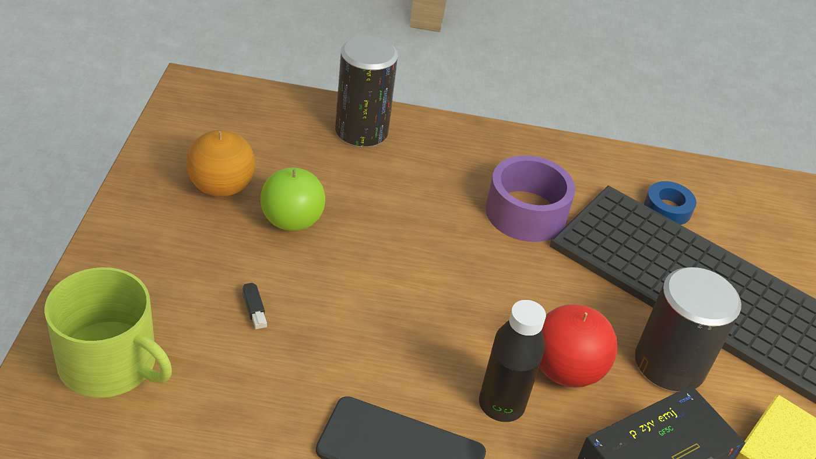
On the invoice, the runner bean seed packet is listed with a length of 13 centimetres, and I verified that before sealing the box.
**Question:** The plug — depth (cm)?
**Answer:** 99

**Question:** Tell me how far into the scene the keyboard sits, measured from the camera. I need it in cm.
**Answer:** 111

